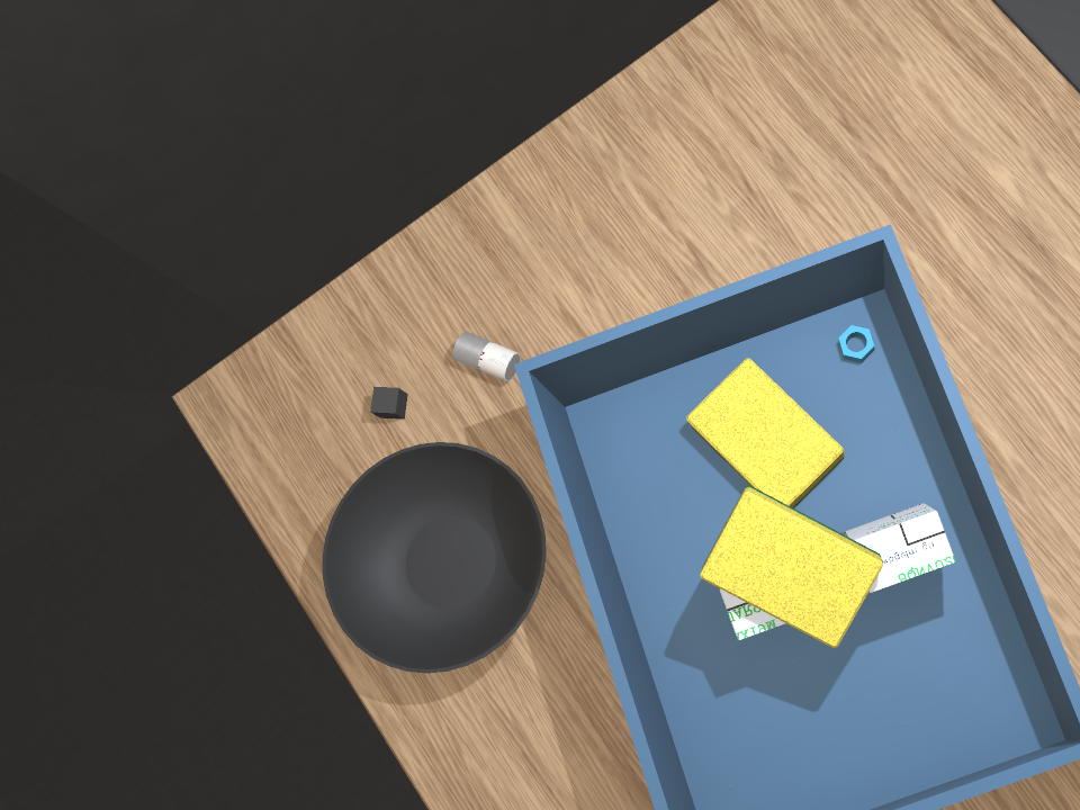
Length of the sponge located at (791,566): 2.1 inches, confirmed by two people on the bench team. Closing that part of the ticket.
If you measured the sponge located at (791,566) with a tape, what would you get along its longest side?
2.1 inches.
